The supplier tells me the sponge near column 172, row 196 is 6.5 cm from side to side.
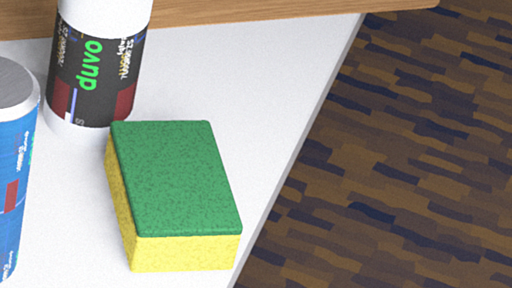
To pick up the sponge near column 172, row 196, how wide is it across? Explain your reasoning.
Physical size ≈ 6.5 cm (as stated)
No estimate is needed, so the answer is 6.5 cm.
